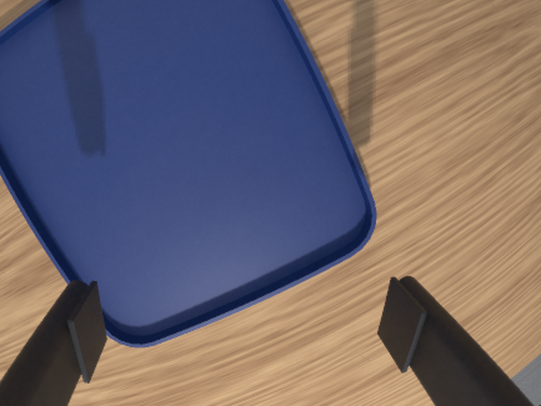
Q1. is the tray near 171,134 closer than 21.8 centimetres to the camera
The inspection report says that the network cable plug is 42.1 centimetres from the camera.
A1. yes

